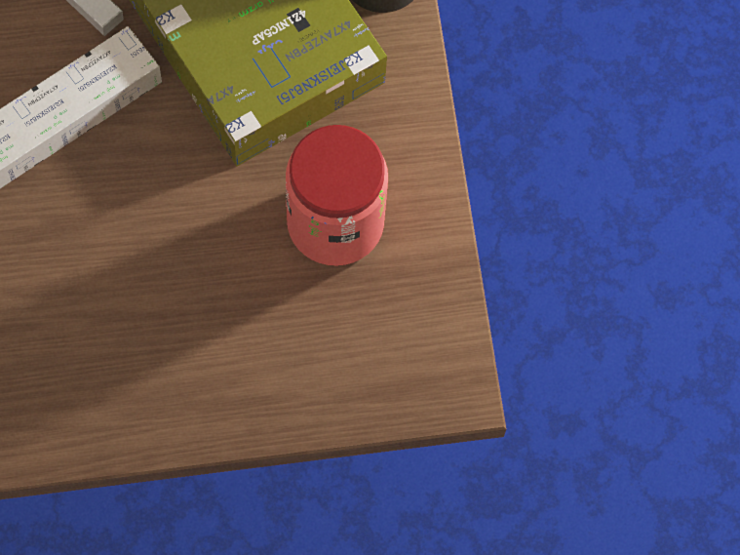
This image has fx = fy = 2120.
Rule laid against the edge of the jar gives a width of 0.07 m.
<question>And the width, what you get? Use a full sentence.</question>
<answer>The span of the jar from edge to edge is 0.07 m.</answer>
